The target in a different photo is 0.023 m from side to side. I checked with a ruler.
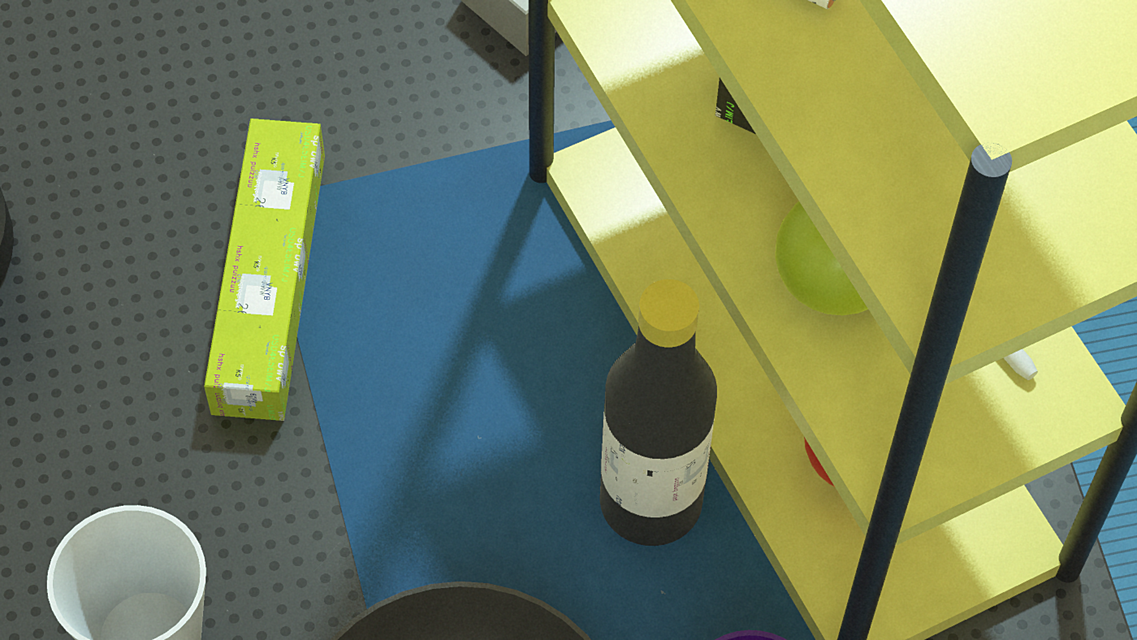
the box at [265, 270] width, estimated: 0.05 m.
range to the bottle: 1.33 m.
